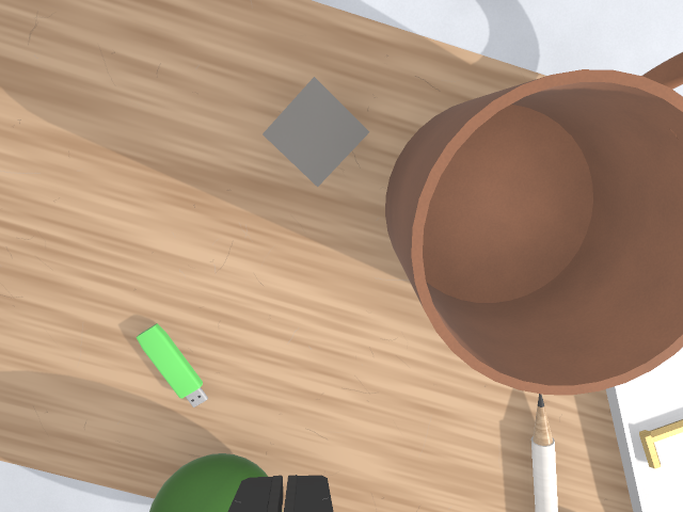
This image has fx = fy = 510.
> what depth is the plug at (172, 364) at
22.6 centimeters
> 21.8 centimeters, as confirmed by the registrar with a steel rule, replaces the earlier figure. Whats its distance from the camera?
21.8 centimeters
